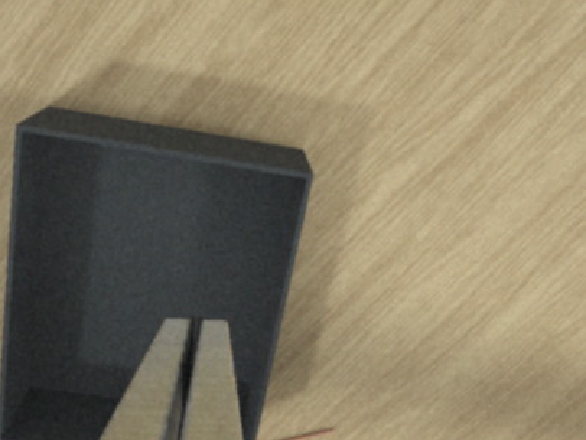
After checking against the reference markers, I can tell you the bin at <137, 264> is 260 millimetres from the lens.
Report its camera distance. It's 260 millimetres, as stated.
